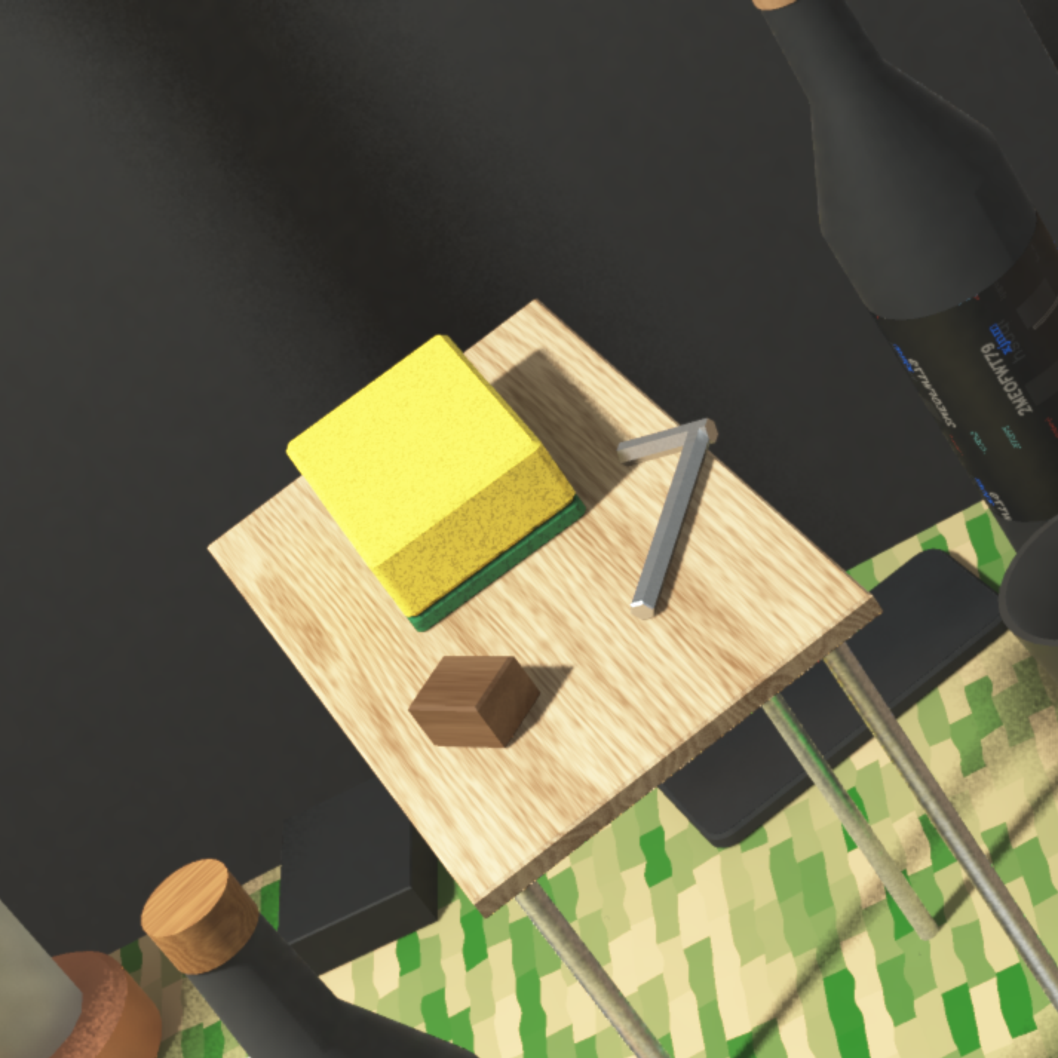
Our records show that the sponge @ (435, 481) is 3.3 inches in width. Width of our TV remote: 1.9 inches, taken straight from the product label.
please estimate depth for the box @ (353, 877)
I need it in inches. 80.2 inches from the camera.
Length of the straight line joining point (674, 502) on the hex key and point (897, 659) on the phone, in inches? It comes to 21.9 inches.
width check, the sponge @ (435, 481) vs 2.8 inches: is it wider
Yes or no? Yes
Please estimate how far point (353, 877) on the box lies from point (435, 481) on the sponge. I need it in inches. I get 24.2 inches.
